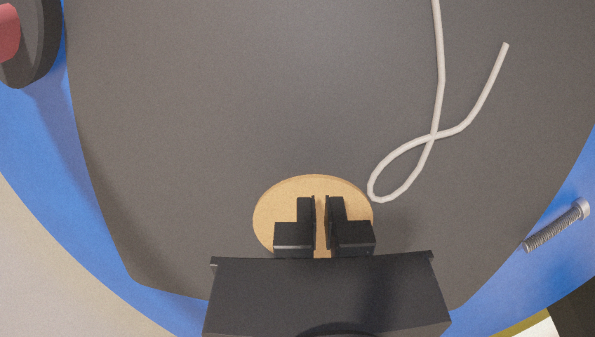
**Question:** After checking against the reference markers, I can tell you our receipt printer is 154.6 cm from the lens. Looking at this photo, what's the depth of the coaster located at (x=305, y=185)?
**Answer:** About 17.8 cm

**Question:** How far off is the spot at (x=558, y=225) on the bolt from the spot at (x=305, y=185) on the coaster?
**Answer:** About 28.1 cm

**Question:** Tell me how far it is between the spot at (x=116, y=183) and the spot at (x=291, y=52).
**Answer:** About 16.7 cm

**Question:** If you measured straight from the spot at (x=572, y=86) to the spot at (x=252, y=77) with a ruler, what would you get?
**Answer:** About 24 cm

